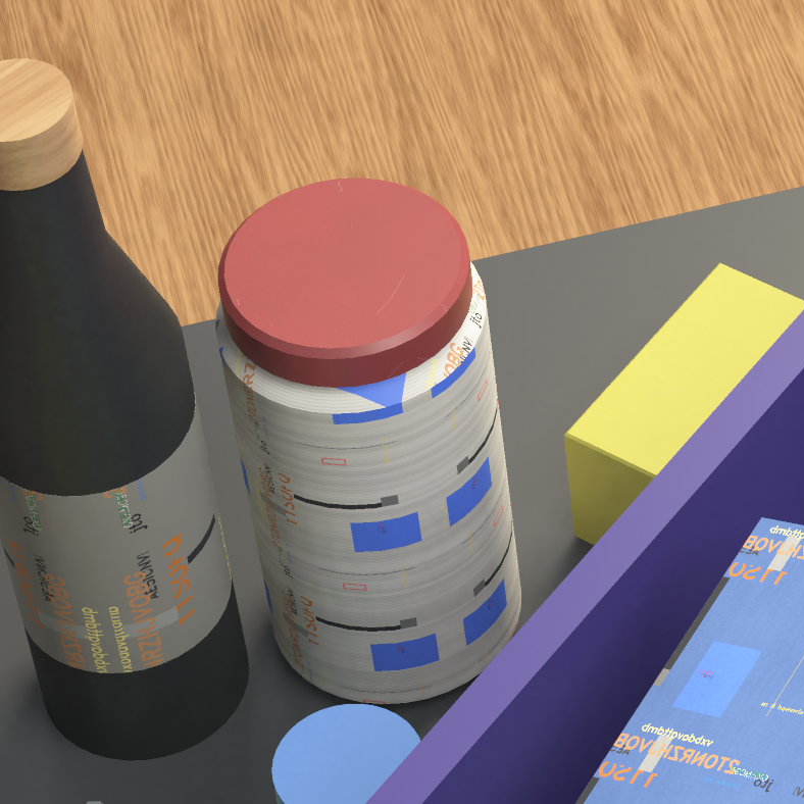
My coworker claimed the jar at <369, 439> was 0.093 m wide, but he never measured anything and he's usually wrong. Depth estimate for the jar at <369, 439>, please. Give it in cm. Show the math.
Physical size ≈ 7.1 cm
Edges: (242, 464), (499, 417)
Apparent size = √((499 - 242)² + (464 - 417)²) = 261 px
Focal length ≈ 4140 px
Distance from the camera = focal length × physical size / apparent size = 4140 × 7.1 / 261 = 112.6 cm
